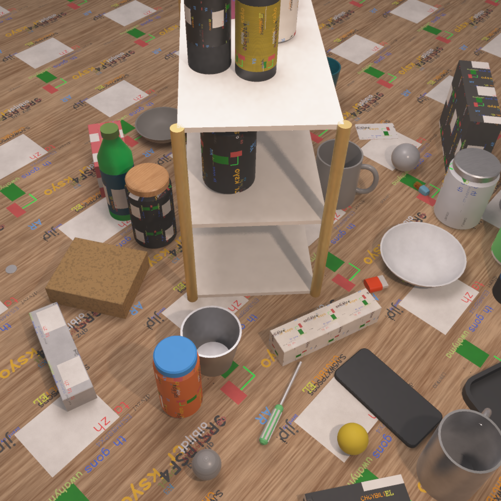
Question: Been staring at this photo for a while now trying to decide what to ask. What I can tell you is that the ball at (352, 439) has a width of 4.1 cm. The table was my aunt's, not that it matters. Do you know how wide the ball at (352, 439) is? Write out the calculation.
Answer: Real span ≈ 4.1 cm (as stated)
Answer: 4.1 cm
